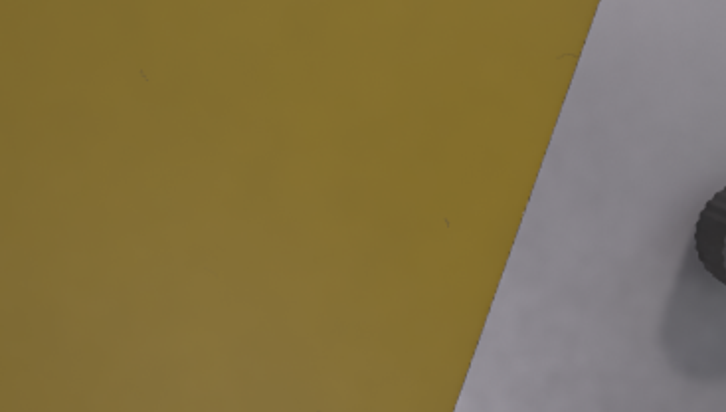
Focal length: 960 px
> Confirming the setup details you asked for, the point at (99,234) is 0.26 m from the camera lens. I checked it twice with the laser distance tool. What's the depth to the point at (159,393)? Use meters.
approximately 0.265 m
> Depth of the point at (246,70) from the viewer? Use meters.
approximately 0.253 m
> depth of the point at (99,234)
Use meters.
0.26 m
